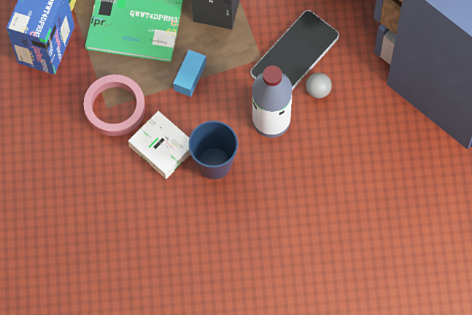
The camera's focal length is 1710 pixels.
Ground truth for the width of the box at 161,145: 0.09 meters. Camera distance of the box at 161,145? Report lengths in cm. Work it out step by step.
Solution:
Real size ≈ 9.0 cm (given)
Edges: (142, 127), (181, 162)
Size in the image = √((181 - 142)² + (162 - 127)²) = 52 px
Distance from the camera = focal length · real size / size in the image = 1710 · 9.0 / 52 = 296.0 cm
